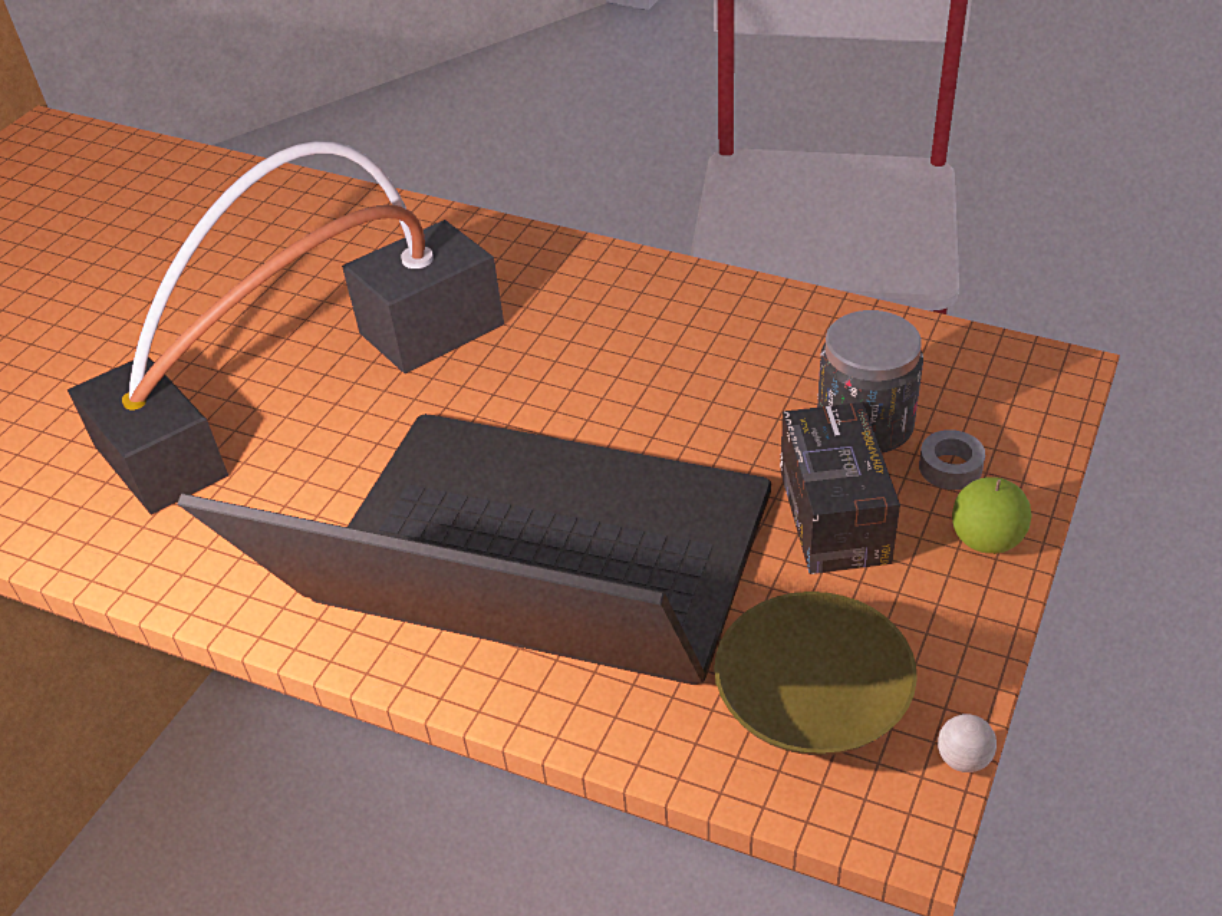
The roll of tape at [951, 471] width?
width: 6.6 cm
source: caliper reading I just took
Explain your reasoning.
Physical size = 6.6 cm (your figure)
No estimate is needed, so the answer is 6.6 cm.
